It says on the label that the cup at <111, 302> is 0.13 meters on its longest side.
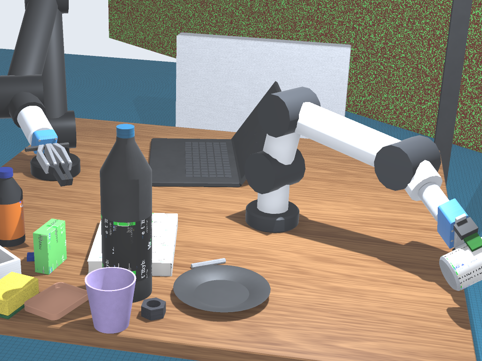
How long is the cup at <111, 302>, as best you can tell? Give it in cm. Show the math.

Physical span ≈ 13.0 cm (your figure)
There's nothing to calculate: the length is 13.0 cm.
